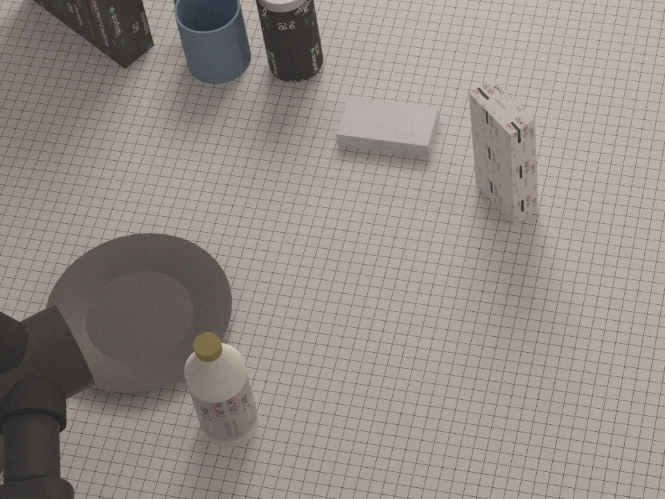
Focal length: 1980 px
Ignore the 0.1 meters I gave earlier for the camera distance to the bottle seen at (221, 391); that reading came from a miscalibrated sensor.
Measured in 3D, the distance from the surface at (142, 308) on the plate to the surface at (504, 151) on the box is 0.47 meters.
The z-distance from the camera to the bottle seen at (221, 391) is 2.16 meters.
